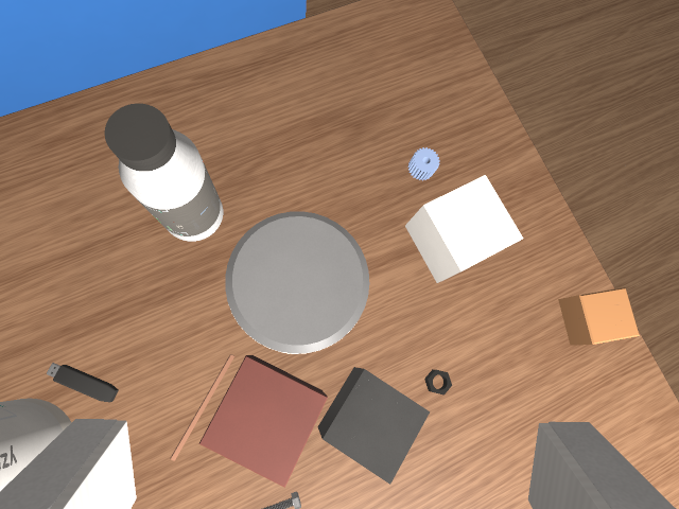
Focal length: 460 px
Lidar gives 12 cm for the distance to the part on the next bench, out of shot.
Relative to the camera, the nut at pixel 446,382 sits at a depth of 33 cm.
